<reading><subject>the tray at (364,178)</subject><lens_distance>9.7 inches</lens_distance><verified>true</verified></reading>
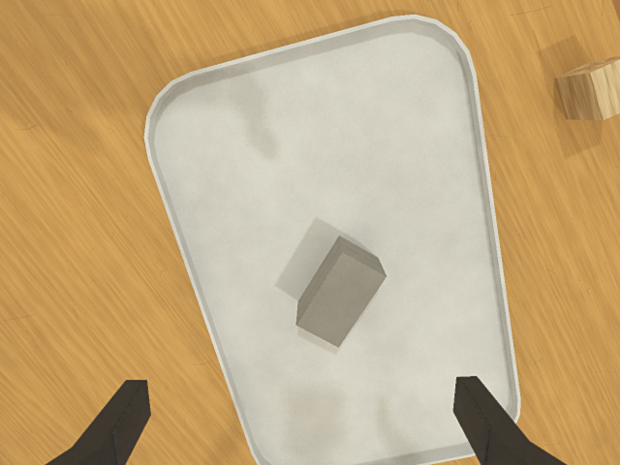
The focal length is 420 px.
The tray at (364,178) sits 9.7 inches from the camera.
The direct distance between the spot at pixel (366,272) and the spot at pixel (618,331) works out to 7.2 inches.
